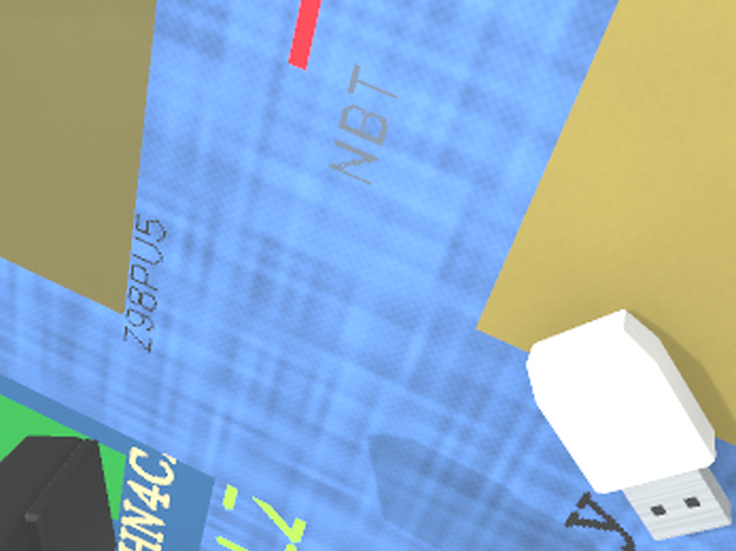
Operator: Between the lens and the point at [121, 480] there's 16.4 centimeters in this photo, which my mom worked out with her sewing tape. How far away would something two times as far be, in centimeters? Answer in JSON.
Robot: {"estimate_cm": 32.8}
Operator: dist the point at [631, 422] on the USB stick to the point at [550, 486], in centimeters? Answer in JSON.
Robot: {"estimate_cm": 2.6}
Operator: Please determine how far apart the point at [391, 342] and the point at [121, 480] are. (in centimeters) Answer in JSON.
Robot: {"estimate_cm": 7.6}
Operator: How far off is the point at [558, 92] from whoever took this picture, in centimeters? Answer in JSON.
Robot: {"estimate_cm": 9.2}
